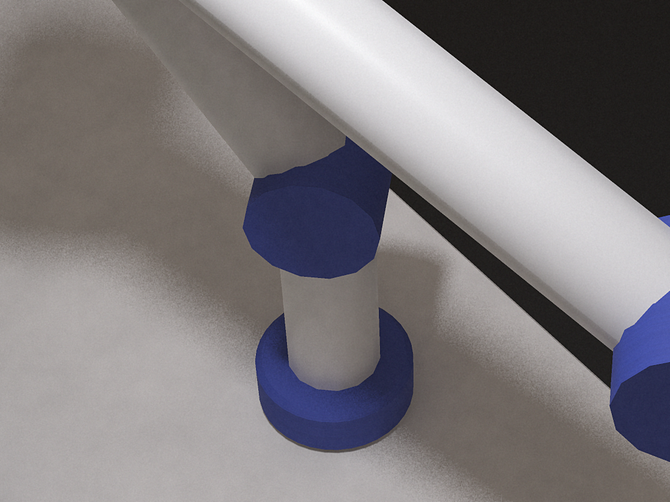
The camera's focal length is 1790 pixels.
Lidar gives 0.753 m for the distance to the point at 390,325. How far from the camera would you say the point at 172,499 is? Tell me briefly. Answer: 0.73 m.
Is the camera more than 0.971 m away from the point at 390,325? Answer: no
